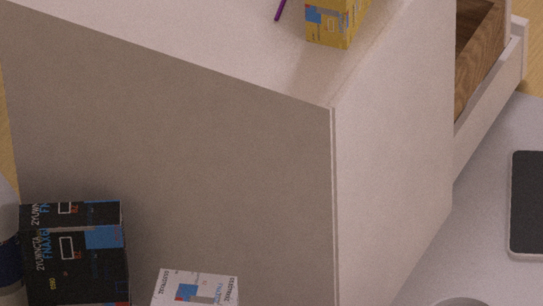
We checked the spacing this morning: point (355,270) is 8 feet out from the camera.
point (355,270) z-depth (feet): 8
